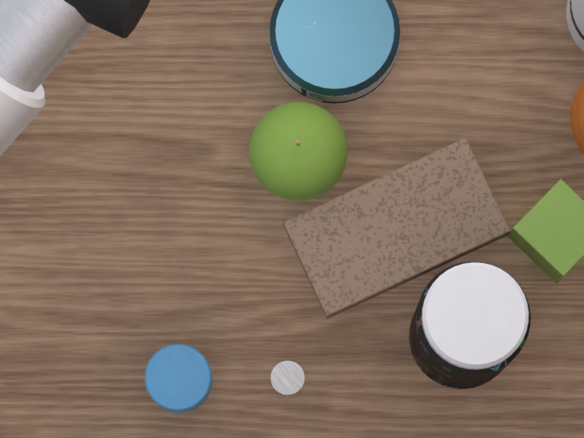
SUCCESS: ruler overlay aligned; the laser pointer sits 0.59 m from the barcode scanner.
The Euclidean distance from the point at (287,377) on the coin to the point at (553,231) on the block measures 0.2 m.
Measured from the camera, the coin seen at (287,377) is 1.64 m away.
